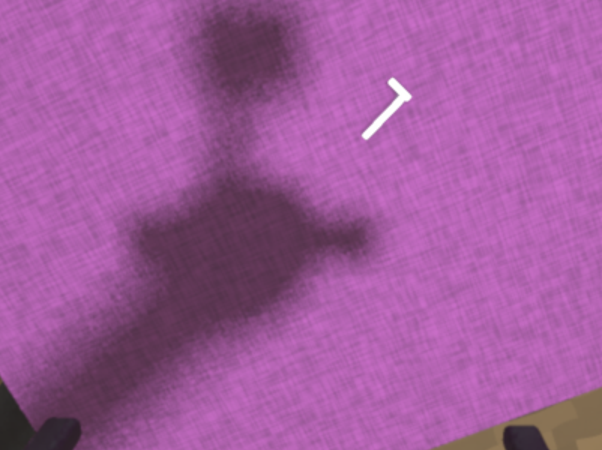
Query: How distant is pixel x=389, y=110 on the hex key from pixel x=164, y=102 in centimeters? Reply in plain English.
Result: Looks like 13.3 centimetres.
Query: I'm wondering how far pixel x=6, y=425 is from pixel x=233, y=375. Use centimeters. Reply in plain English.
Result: They're about 40 centimetres apart.
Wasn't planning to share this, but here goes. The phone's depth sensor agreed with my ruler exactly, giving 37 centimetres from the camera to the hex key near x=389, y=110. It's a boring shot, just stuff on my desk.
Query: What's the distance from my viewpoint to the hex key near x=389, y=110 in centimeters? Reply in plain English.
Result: The camera is 37 centimetres from the hex key near x=389, y=110.
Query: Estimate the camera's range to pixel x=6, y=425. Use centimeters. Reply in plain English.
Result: 68.8 centimetres from the camera.
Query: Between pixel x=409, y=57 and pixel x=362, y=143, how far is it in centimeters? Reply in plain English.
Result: 5.6 centimetres
